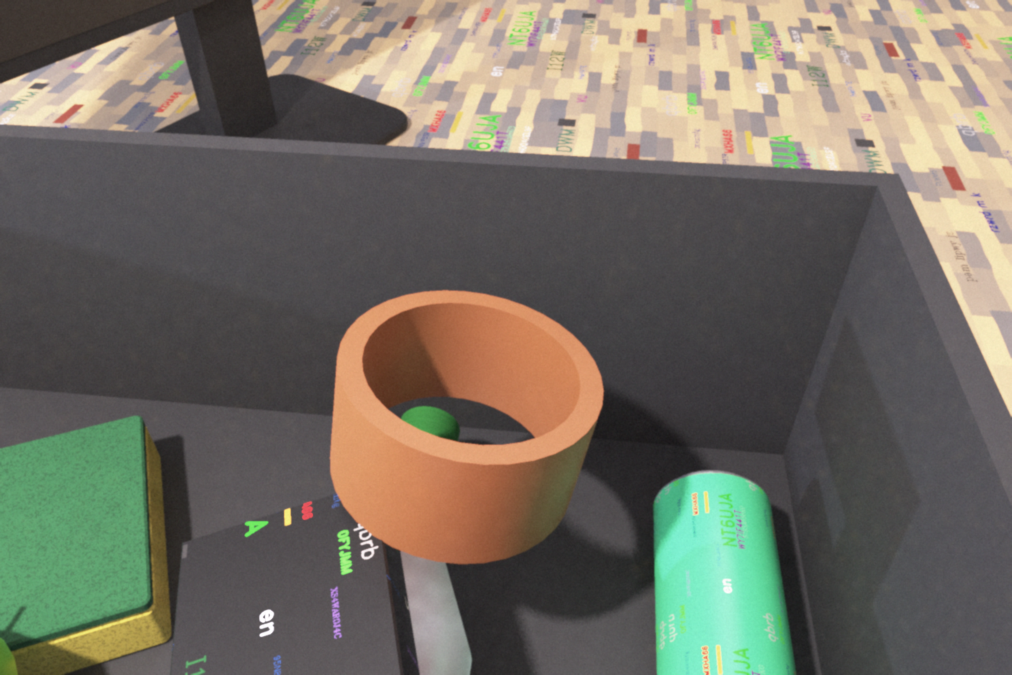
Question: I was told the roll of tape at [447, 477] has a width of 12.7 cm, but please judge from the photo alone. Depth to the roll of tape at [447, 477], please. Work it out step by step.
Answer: Physical span ≈ 8.4 cm
Edges: (334, 396), (583, 458)
Apparent span = sqrt((583 - 334)^2 + (458 - 396)^2) = 257 px
Focal length ≈ 810 px
Depth = focal length * physical span / apparent span = 810 * 8.4 / 257 = 26.5 cm
